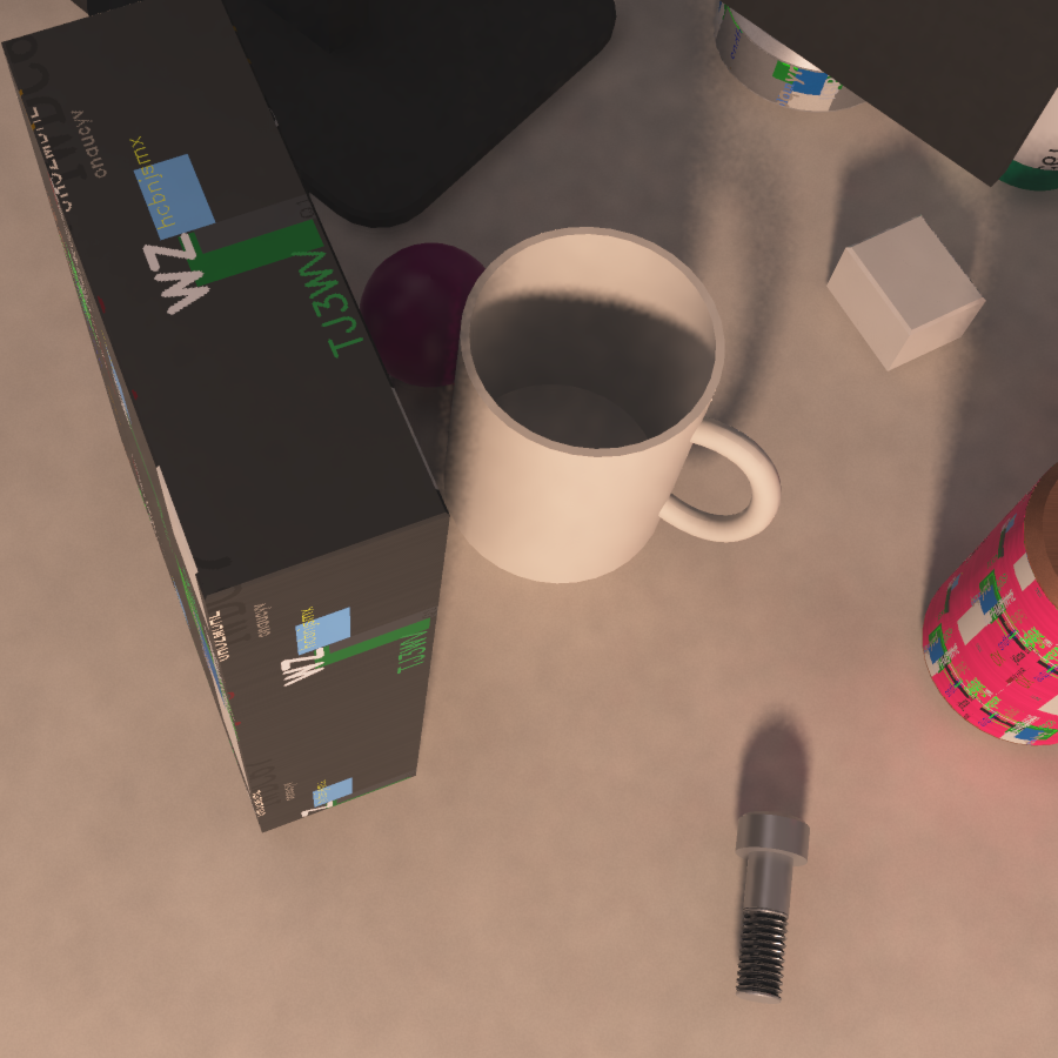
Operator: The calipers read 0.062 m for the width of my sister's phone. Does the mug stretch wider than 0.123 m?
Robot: no
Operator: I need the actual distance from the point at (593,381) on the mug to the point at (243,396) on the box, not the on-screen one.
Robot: Close to 0.287 m.
